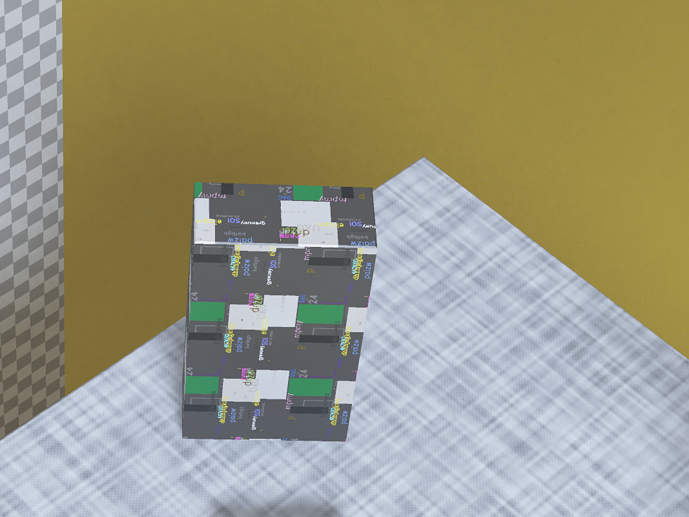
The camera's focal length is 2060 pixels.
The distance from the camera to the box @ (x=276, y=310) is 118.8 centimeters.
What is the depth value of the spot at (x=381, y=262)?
139.1 centimeters.
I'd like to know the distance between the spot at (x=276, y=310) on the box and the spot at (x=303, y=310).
1.6 centimeters.
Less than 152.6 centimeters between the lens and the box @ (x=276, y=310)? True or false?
True.
